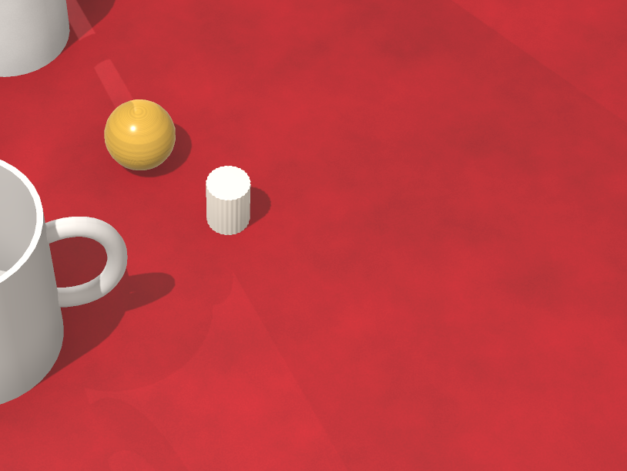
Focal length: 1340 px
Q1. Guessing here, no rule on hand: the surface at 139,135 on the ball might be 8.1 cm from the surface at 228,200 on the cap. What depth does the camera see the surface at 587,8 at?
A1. 86 cm.

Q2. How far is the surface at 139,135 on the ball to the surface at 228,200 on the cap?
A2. 6.4 cm.

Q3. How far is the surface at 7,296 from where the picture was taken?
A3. 60.6 cm.

